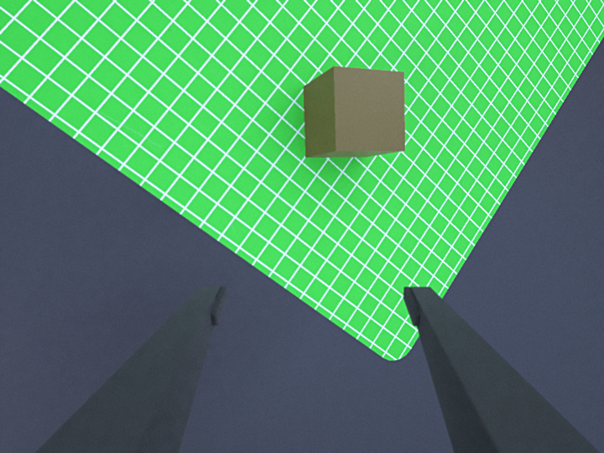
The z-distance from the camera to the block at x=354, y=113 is 16.5 cm.
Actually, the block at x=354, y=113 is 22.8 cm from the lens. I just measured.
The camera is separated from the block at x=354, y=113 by 22.8 cm.
